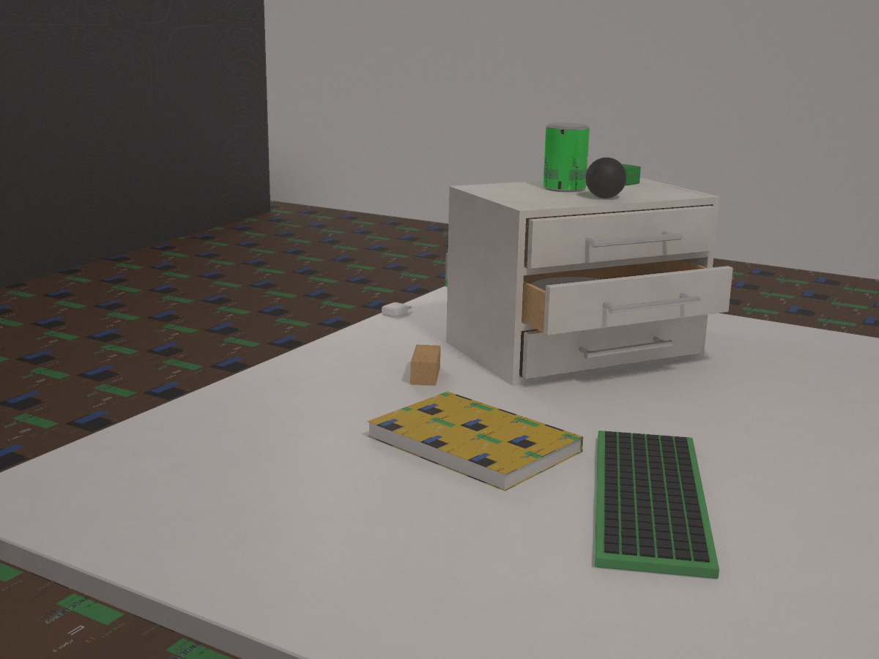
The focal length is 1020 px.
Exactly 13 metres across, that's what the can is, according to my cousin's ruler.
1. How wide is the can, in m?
That 13 metres doesn't fit this picture. I'd estimate 0.07 metres.
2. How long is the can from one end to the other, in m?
roughly 0.11 metres
